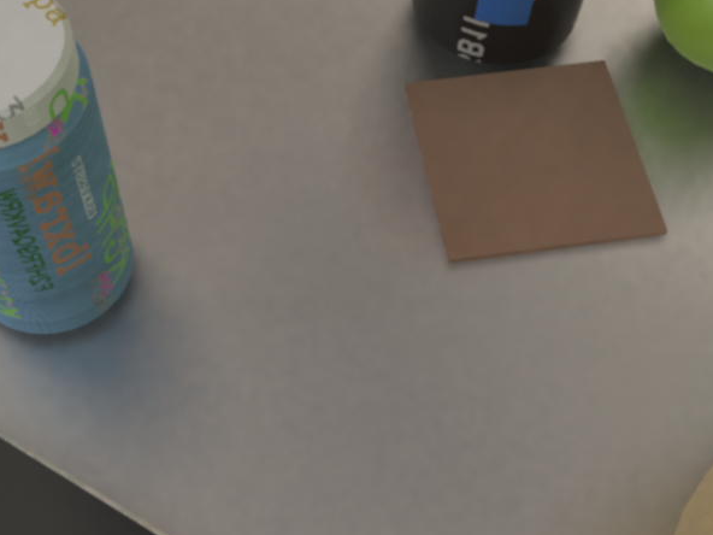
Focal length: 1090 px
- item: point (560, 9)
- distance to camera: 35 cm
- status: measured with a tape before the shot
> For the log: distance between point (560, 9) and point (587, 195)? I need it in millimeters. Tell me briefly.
60 millimetres
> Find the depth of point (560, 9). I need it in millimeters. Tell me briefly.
The answer is 350 millimetres.
